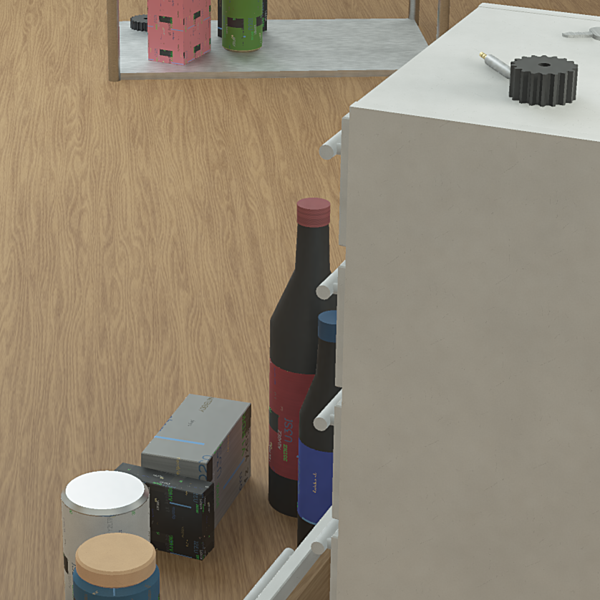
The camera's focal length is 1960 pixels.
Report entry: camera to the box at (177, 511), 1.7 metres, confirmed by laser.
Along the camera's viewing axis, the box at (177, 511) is 1.7 metres out.
